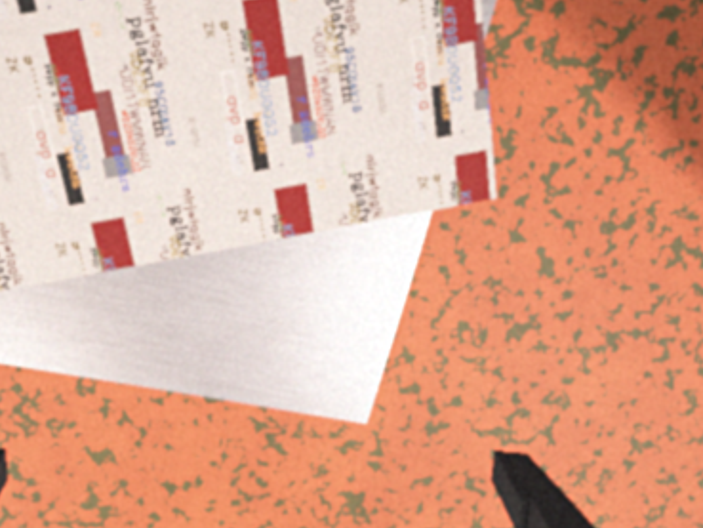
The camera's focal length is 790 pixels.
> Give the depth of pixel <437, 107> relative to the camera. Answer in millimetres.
435 millimetres.
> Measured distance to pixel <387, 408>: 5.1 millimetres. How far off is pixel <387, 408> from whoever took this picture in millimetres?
I think there's been a mix-up: it looks like 499 millimetres, not 5.1 millimetres.
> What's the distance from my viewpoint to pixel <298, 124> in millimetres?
423 millimetres.
